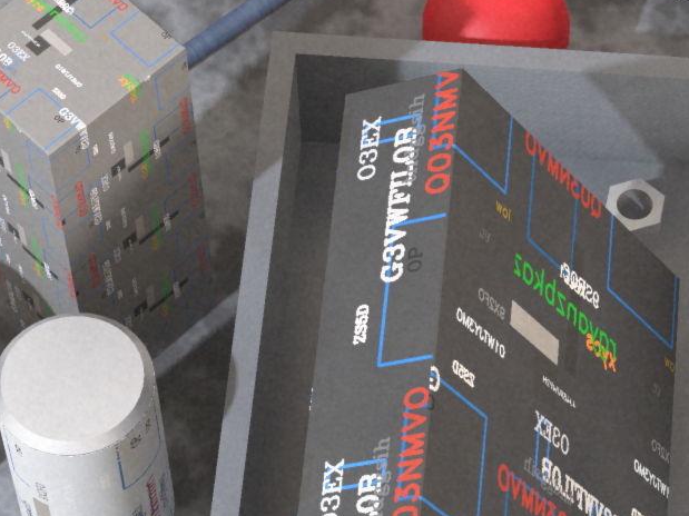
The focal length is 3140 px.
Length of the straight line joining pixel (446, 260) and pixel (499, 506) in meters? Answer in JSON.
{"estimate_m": 0.1}
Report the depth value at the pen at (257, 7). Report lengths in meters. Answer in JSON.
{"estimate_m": 1.51}
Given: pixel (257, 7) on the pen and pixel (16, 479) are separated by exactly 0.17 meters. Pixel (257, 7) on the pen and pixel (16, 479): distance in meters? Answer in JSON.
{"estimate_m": 0.17}
